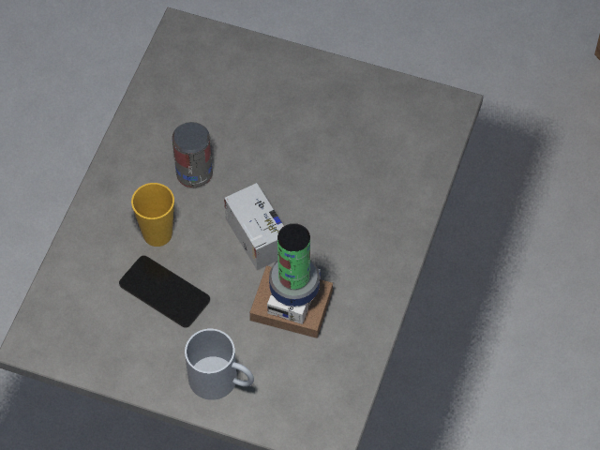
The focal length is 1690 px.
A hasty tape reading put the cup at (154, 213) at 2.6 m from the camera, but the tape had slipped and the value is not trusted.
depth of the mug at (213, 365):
2.87 m
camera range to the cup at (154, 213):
2.99 m
